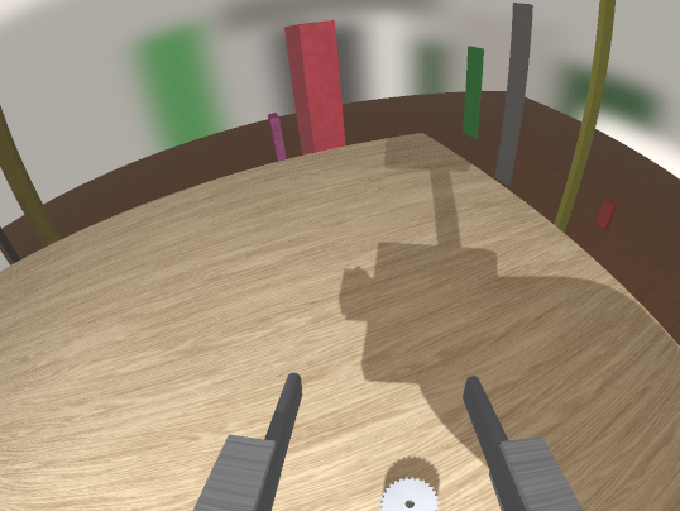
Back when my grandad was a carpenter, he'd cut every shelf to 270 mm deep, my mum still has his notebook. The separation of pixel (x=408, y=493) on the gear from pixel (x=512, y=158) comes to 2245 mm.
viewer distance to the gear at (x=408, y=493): 162 mm
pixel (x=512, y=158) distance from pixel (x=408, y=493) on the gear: 2245 mm
